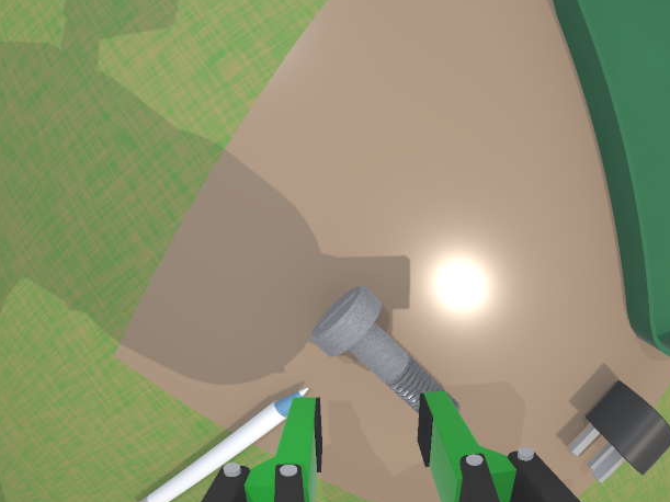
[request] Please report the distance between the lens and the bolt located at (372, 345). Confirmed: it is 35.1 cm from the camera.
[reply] 35.1 cm
